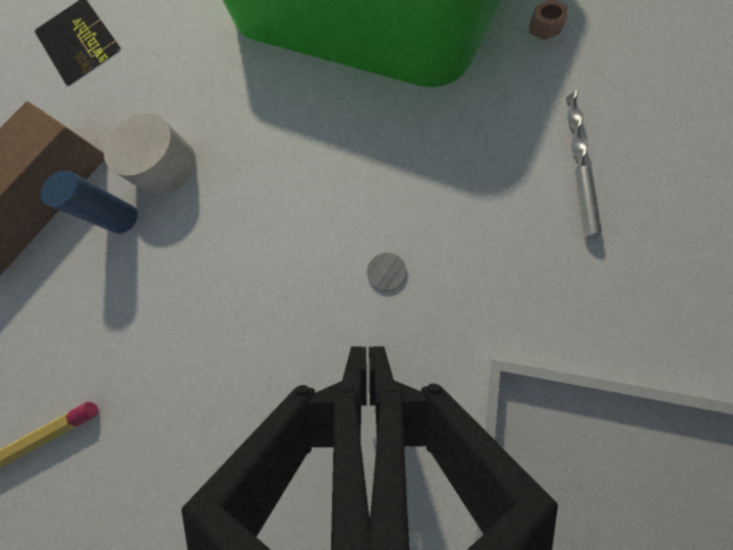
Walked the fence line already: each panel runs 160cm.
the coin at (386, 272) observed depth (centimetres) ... 18
